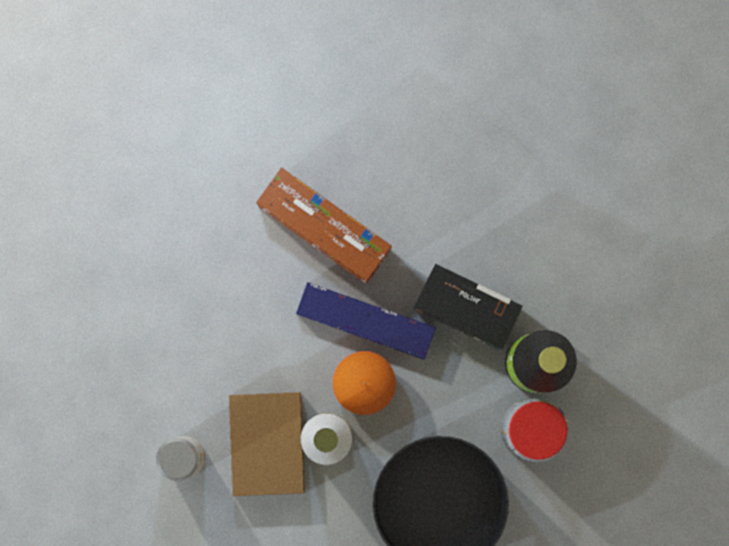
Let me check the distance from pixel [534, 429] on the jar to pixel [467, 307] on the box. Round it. 0.2 meters
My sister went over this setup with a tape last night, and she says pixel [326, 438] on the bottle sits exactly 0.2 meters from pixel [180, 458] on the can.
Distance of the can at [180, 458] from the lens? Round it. 3 meters
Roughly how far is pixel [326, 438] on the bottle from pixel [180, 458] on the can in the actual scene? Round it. 0.2 meters
